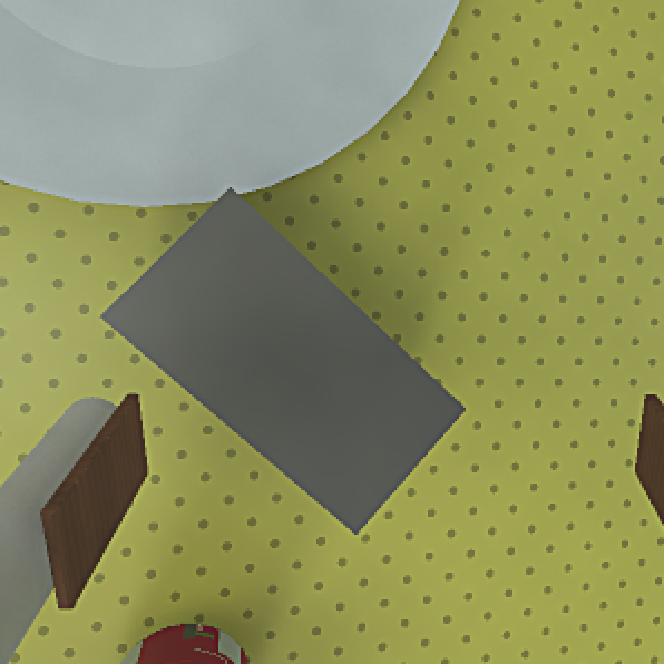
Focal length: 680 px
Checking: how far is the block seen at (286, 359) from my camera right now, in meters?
0.209
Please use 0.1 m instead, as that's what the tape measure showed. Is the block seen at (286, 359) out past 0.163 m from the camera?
no
